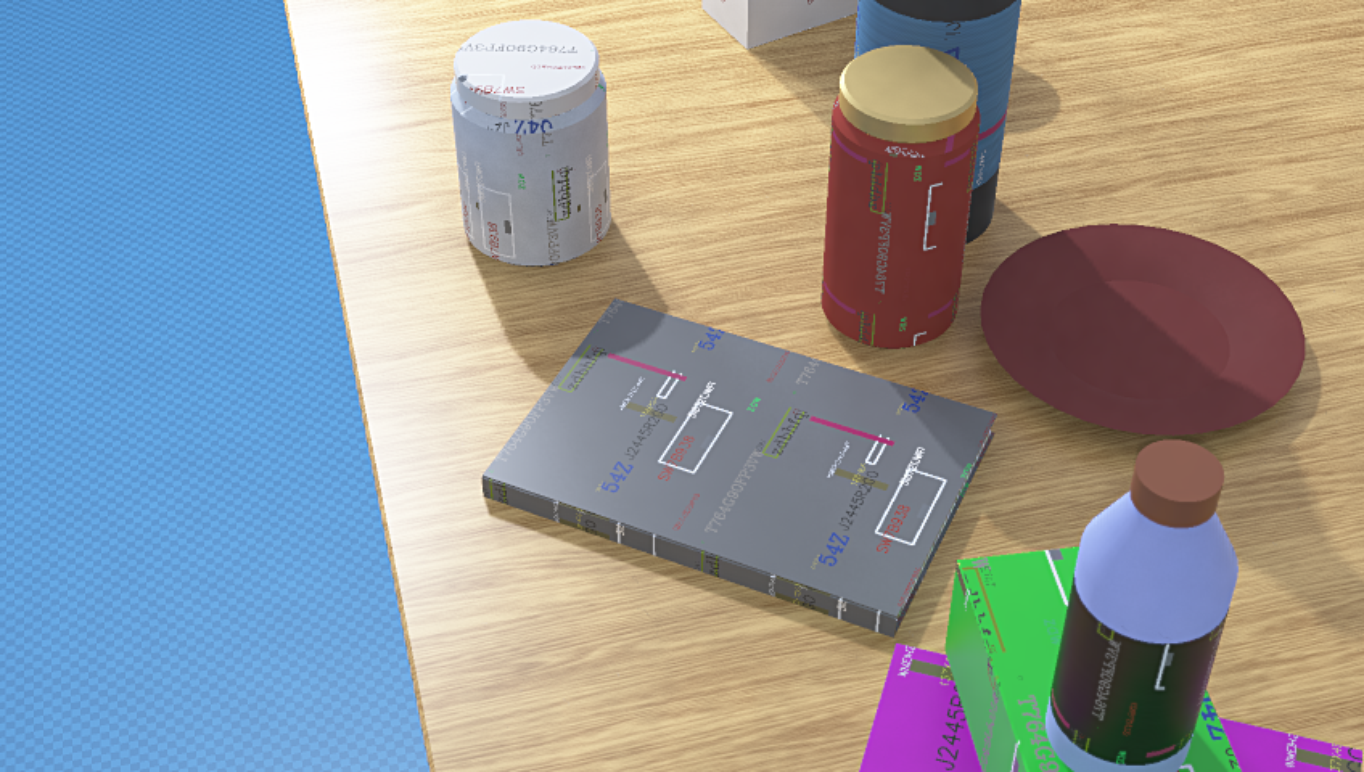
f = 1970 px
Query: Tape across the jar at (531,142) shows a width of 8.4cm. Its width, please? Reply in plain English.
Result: According to the information above, 8.4cm.
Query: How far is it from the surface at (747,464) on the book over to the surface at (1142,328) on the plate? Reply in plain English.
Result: It comes to 24.8cm.
